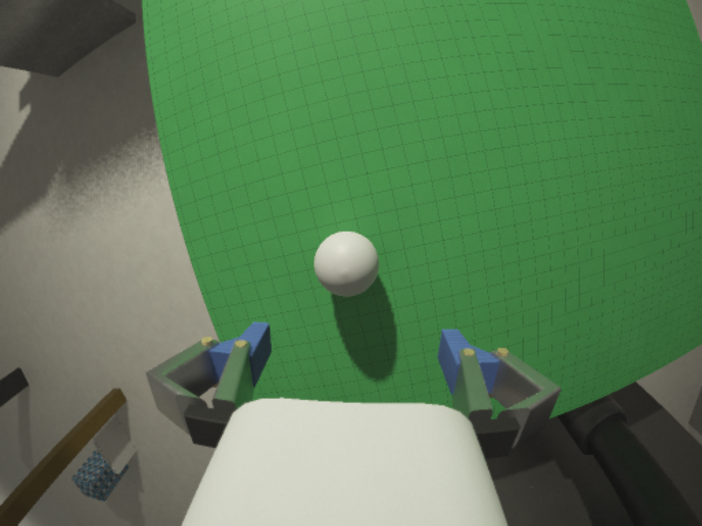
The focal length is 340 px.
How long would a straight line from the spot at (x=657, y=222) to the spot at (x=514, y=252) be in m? 0.221 m.
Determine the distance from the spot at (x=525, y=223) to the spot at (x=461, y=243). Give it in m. 0.072 m.
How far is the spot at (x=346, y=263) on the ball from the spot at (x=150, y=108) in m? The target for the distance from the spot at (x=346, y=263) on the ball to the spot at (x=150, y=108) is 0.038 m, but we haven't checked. 1.412 m.
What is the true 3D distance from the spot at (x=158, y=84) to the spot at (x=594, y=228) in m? 0.498 m.
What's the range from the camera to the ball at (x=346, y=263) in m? 0.264 m.
